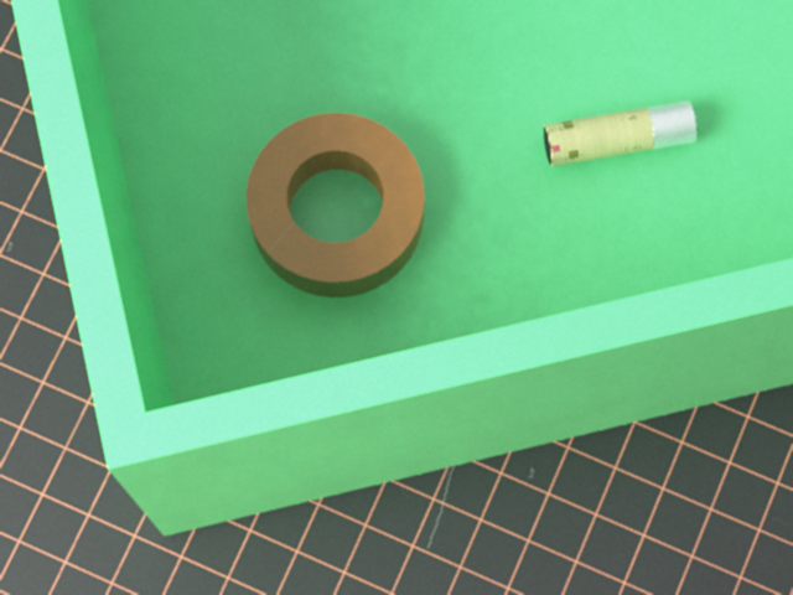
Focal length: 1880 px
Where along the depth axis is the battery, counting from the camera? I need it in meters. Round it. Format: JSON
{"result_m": 0.63}
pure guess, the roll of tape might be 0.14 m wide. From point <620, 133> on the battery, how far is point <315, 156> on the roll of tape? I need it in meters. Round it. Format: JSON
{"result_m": 0.1}
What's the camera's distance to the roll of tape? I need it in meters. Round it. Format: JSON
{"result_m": 0.62}
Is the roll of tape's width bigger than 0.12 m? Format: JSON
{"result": false}
